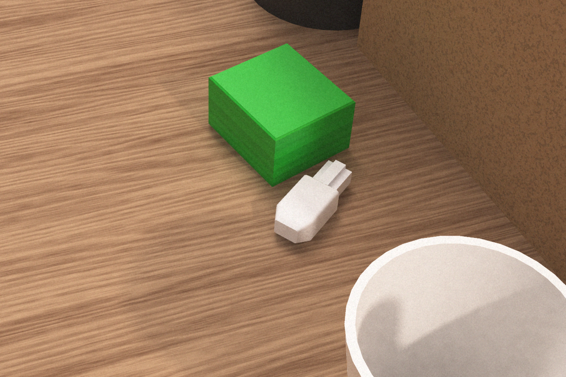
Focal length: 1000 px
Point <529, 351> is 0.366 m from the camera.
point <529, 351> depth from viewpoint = 0.366 m.
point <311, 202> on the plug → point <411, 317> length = 0.109 m.
